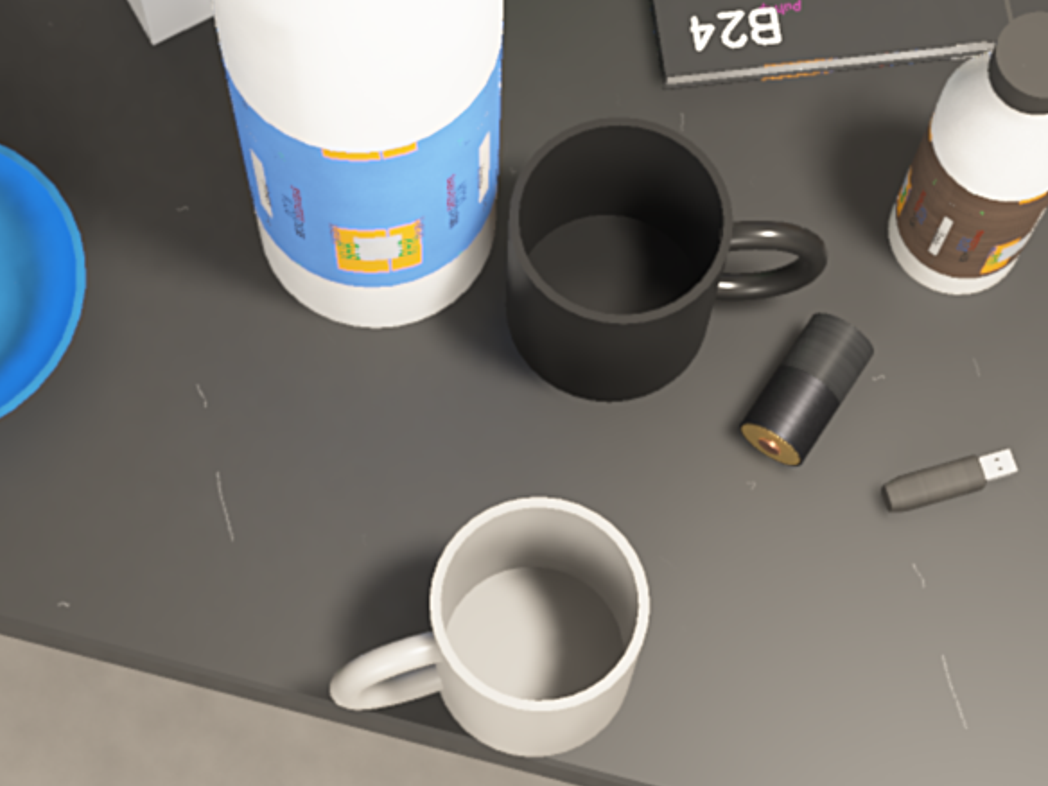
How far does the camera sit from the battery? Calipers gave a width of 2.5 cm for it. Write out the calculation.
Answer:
Real span ≈ 2.5 cm (given)
Edges: (778, 369), (836, 408)
Span in the image = √((836 − 778)² + (408 − 369)²) = 70 px
Focal length ≈ 2400 px
Distance = focal length × real span ÷ span in the image = 2400 × 2.5 ÷ 70 = 85.7 cm
